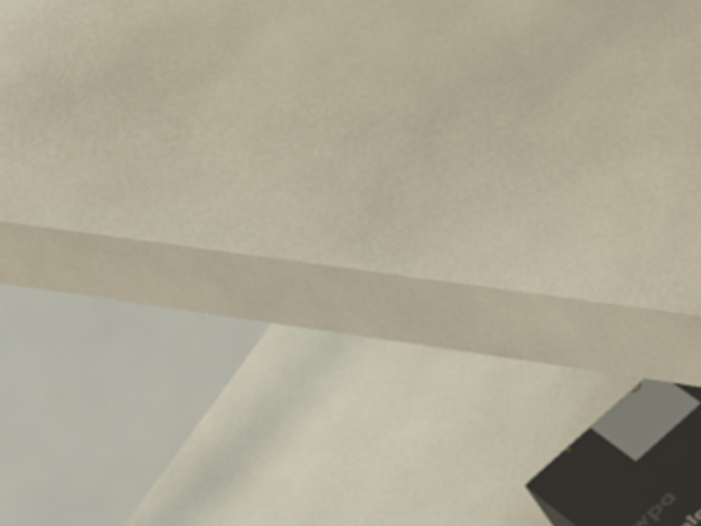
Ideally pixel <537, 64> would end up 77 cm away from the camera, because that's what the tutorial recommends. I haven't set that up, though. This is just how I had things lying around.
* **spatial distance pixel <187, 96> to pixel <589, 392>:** 24.2 cm
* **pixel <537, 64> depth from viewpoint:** 80.8 cm
